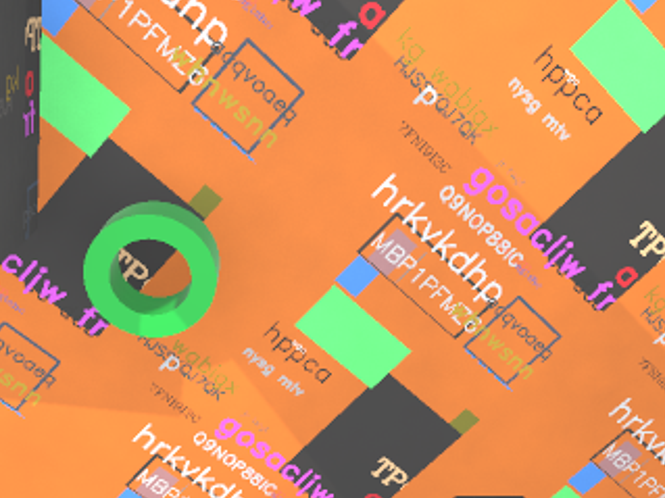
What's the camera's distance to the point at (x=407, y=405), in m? 0.333 meters
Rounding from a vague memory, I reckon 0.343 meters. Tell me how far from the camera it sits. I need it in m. 0.333 meters
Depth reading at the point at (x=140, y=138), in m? 0.285 meters
